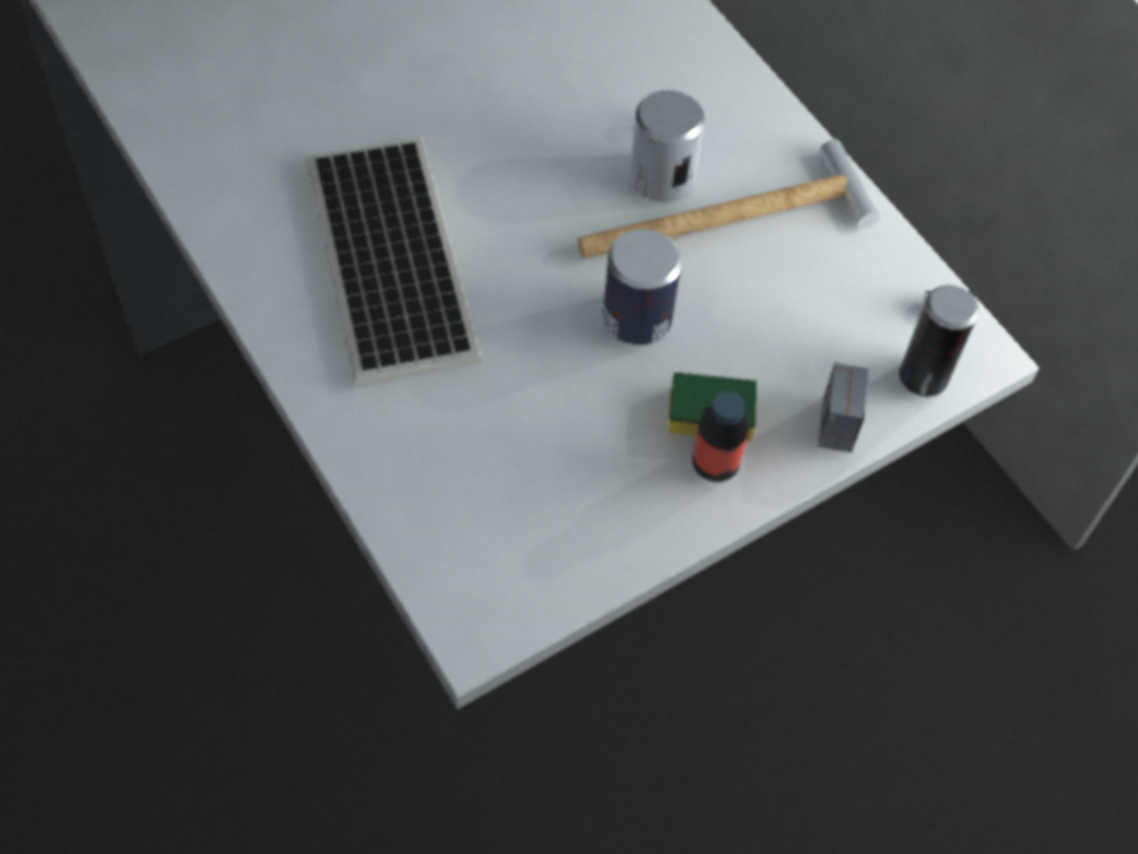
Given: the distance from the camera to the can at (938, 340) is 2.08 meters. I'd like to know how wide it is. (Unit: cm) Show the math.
Depth = 208.0 cm (from the question)
Endpoints: (914, 330), (961, 351)
Size in pixels = √((961 - 914)² + (351 - 330)²) = 51 px
Focal length ≈ 1600 px
Actual size = depth · size in pixels / focal length = 208.0 · 51 / 1600 = 6.6 cm
